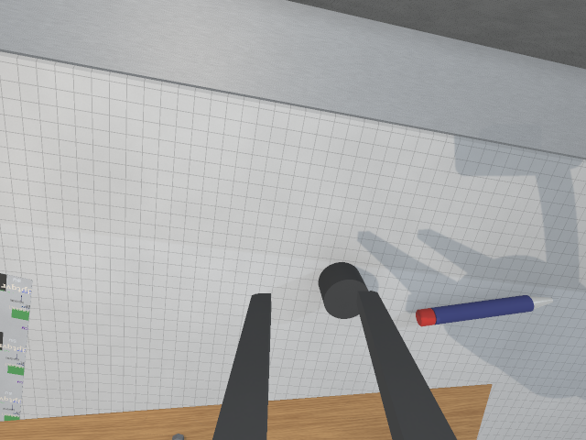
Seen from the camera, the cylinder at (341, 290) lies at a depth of 25.3 cm.
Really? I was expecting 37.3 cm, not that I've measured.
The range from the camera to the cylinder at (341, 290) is 25.3 cm.
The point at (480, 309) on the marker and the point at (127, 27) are 90.4 cm apart.
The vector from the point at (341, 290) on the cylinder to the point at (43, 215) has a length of 21 cm.
